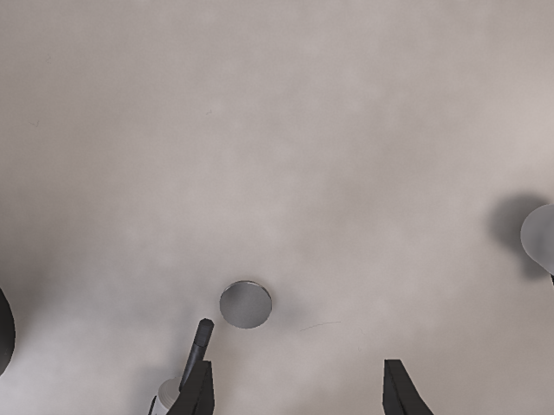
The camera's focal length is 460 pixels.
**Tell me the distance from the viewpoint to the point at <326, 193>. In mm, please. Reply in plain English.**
It's roughly 182mm from the lens.

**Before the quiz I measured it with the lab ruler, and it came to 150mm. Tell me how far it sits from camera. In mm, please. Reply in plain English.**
Depth: 150mm.

